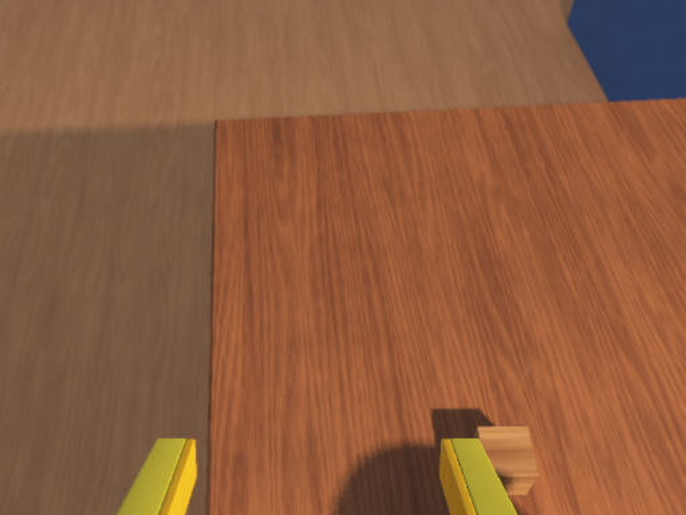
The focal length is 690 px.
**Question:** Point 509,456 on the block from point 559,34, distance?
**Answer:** 2134 mm

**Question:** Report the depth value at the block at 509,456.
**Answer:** 291 mm

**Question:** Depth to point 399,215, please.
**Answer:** 407 mm

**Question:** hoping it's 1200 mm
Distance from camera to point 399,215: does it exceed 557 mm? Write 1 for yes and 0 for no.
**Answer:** 0

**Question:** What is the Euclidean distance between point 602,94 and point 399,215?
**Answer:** 1792 mm

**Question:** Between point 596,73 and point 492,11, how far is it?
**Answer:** 431 mm

